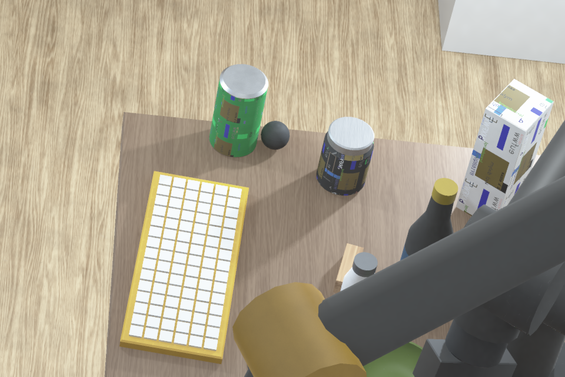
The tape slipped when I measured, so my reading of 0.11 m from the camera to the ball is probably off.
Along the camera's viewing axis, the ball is 3 m out.
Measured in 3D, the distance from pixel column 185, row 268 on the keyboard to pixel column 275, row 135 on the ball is 0.27 m.
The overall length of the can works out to 0.13 m.
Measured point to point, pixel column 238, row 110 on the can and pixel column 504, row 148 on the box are 0.36 m apart.
